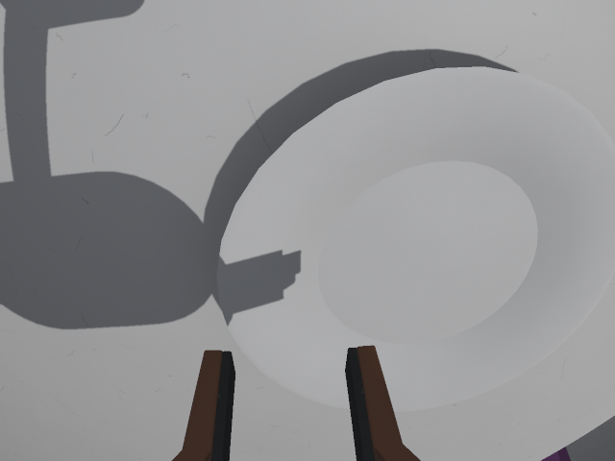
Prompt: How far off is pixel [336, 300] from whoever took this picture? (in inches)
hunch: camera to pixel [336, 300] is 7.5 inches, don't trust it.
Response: 6.4

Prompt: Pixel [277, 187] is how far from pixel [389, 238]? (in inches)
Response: 1.9

